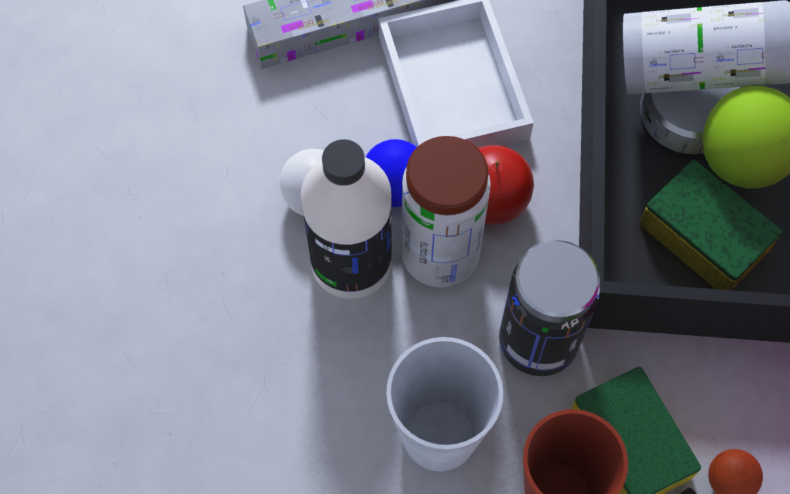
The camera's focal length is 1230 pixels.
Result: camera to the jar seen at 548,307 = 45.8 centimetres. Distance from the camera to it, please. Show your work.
Depth = 45.8 cm (as stated)
So the depth is 45.8 cm.
